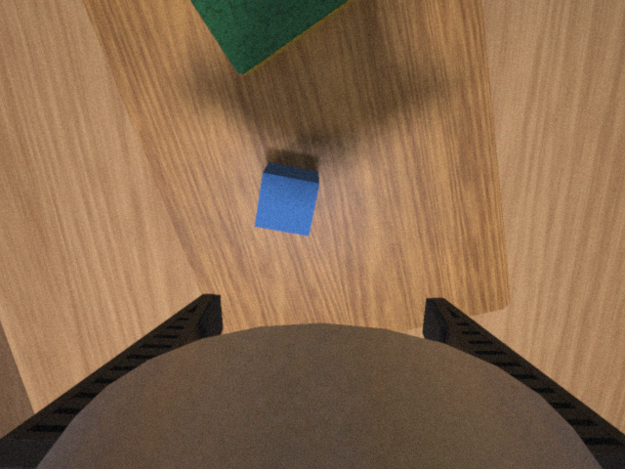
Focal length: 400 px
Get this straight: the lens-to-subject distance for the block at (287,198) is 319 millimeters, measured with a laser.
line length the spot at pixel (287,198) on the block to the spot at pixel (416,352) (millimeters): 267
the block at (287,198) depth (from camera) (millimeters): 319
